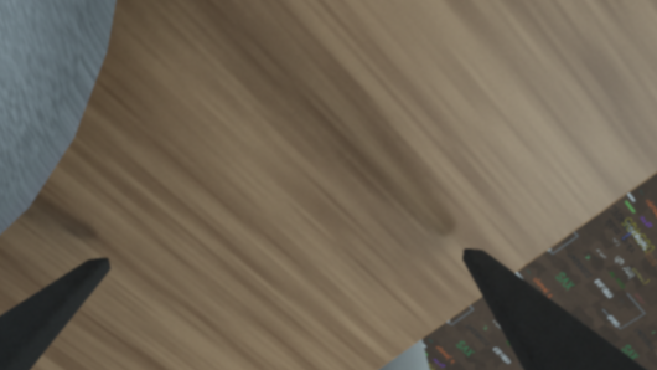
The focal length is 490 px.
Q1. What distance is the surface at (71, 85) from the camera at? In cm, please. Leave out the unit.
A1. 8.6

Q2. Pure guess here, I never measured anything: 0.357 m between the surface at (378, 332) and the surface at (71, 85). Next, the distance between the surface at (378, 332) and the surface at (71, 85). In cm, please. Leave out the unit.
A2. 9.5

